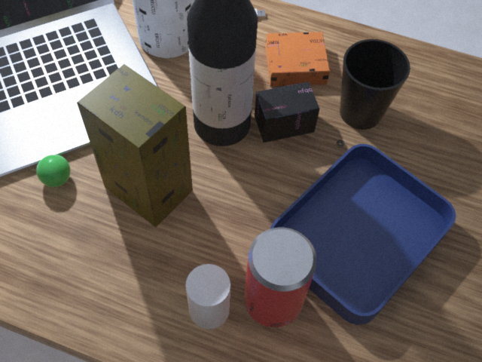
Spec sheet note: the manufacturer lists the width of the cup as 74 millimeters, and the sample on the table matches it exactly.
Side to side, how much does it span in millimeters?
74 millimeters
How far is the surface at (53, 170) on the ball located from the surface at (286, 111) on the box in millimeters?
about 292 millimeters
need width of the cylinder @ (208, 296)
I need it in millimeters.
about 42 millimeters
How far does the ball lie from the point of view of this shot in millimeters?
about 713 millimeters
